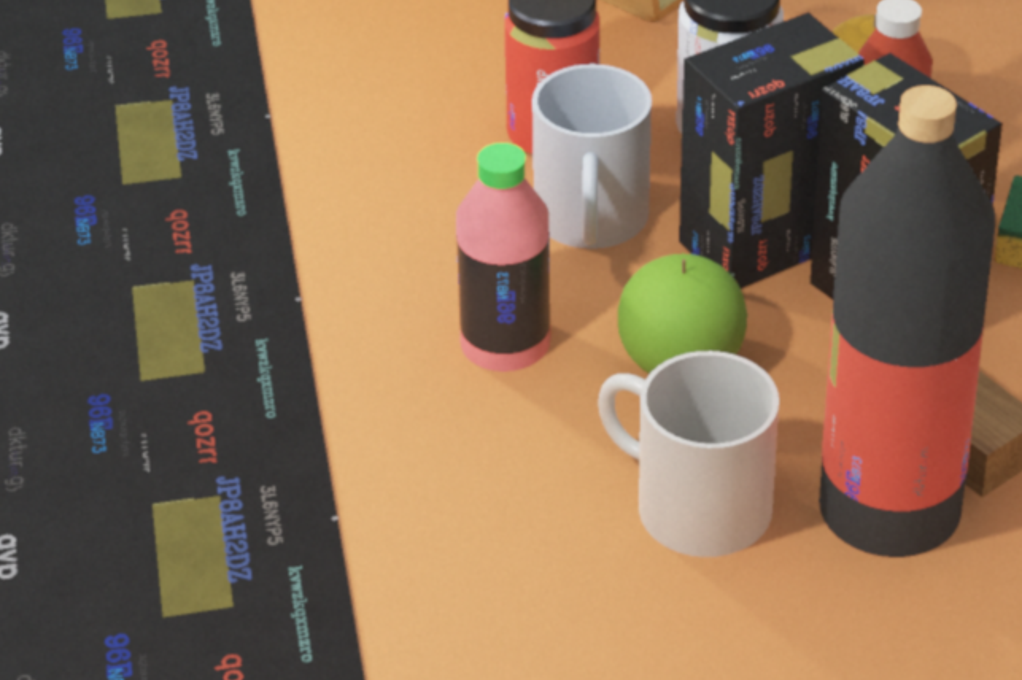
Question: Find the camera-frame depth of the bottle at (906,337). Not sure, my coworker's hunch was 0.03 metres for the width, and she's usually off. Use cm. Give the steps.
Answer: True size ≈ 8.6 cm
Edge pixels: (832, 315), (982, 327)
Size in the image = √((982 - 832)² + (327 - 315)²) = 150 px
Focal length ≈ 2680 px
Distance = focal length · true size / size in the image = 2680 · 8.6 / 150 = 153.7 cm
